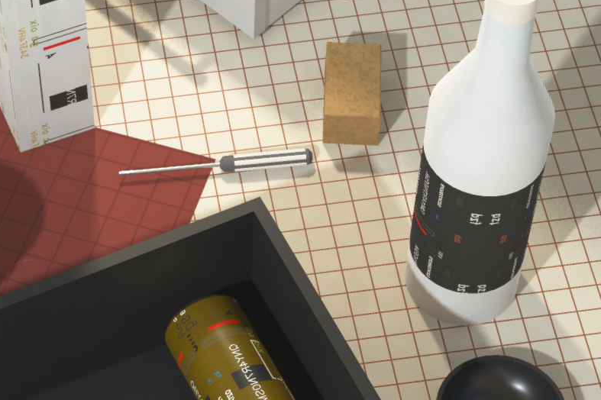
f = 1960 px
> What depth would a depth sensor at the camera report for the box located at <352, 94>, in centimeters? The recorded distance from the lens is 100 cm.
Based on your figure, 100 cm.
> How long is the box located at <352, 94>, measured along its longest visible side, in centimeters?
5.3 cm.
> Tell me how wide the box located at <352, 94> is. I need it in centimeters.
2.9 cm
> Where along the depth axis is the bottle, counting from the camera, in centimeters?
That's 84.1 cm.
